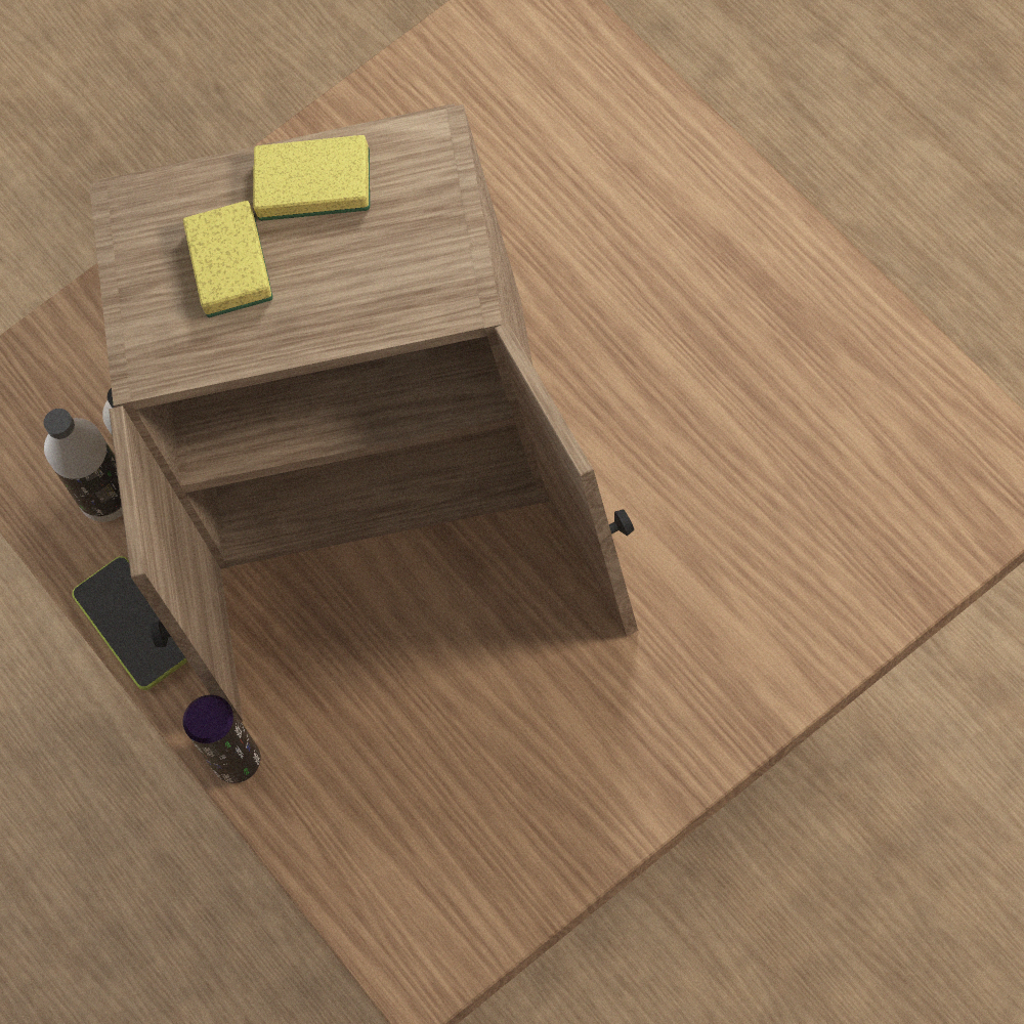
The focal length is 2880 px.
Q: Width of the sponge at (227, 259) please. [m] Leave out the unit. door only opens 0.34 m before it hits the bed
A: 0.07
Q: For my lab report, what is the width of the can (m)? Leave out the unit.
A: 0.05
